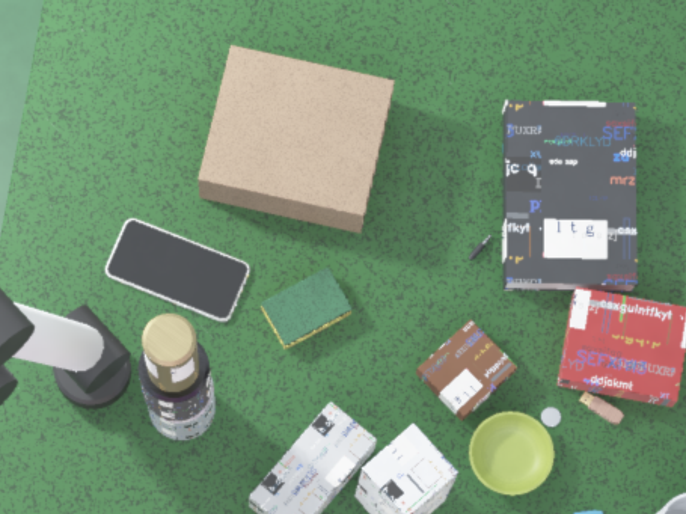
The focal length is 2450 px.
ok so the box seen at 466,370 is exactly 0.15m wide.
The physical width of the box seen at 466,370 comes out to 0.15m.
